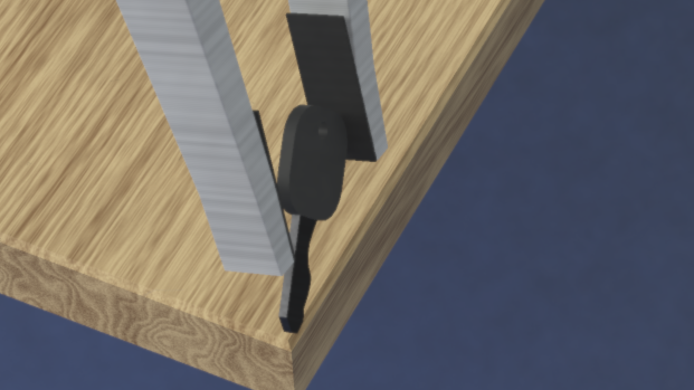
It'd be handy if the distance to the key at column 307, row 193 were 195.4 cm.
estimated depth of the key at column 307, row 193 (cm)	67.3
